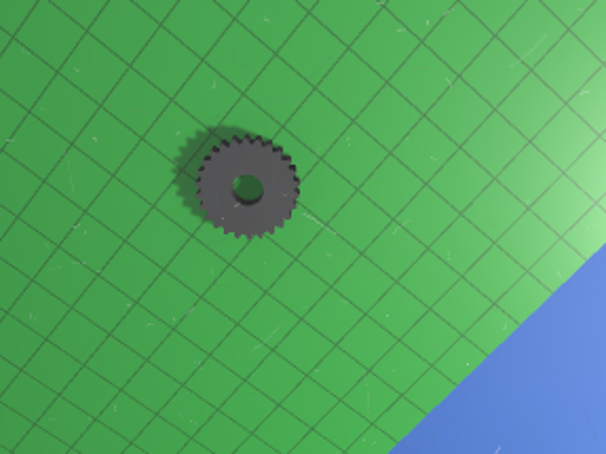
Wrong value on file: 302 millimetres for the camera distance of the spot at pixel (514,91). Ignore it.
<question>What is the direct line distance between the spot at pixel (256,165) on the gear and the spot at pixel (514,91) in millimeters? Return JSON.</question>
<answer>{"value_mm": 109}</answer>
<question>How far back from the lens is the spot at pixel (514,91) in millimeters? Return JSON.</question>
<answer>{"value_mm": 339}</answer>
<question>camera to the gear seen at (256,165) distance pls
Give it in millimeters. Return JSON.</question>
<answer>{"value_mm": 340}</answer>
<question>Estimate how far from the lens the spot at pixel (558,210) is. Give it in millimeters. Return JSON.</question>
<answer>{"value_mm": 355}</answer>
